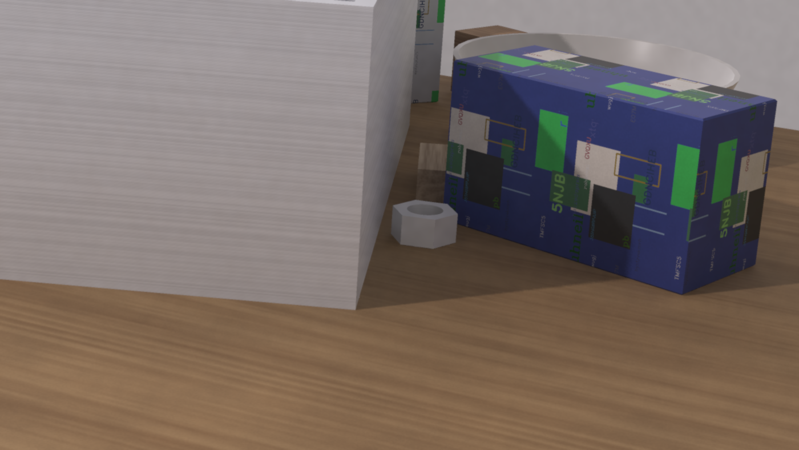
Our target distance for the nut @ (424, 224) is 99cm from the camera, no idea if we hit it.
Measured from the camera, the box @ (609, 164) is 72cm away.
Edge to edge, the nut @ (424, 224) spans 3cm.
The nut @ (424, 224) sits 74cm from the camera.
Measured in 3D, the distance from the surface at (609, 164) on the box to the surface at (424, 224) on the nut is 9cm.
